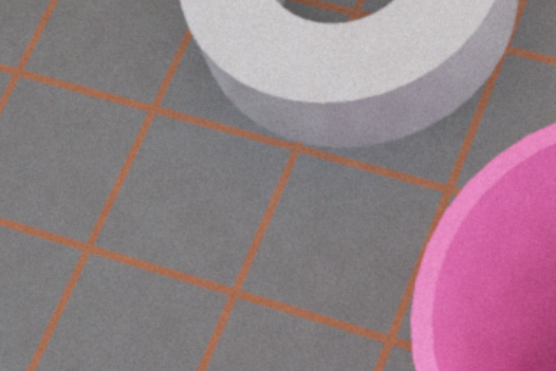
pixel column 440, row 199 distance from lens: 357 millimeters.
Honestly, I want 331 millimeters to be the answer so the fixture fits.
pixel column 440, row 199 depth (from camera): 357 millimeters.
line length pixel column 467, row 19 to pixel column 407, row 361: 67 millimeters.
